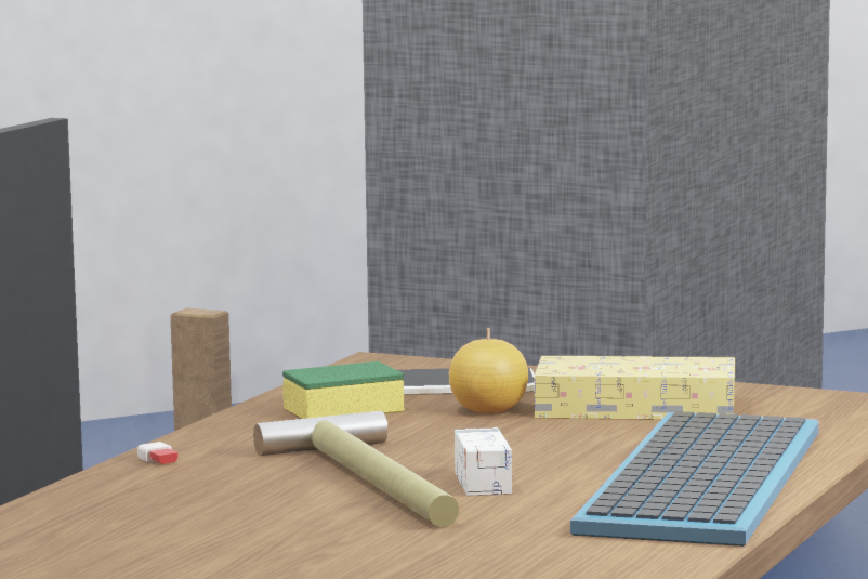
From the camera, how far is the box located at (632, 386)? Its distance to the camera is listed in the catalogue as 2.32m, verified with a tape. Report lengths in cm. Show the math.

Distance = 232.0 cm (your figure)
No estimate is needed, so the answer is 232.0 cm.
